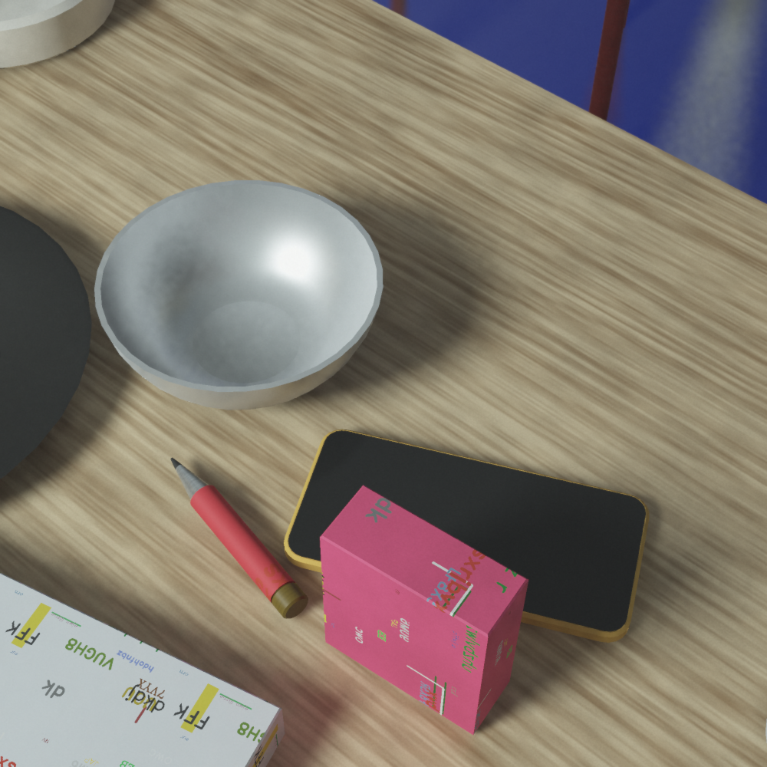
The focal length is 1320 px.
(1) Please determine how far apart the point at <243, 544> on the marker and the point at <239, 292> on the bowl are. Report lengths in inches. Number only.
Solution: 6.4
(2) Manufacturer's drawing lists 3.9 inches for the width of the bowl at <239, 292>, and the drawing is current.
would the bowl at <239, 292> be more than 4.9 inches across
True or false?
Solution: False.
